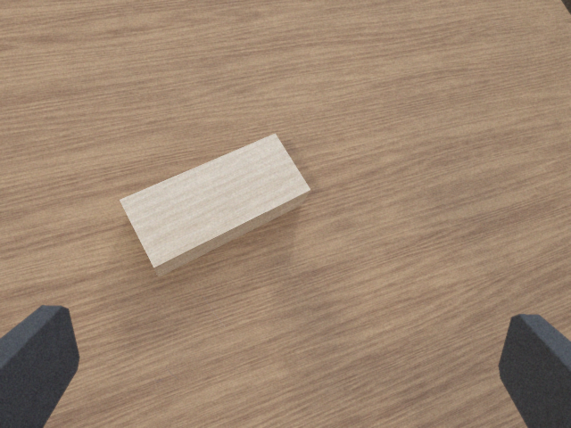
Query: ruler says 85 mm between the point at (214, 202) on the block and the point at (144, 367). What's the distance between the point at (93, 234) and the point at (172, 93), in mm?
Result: 96
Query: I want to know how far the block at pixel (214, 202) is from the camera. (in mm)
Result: 207
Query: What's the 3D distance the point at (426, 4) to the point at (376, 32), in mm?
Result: 55
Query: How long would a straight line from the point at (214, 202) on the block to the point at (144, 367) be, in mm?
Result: 85
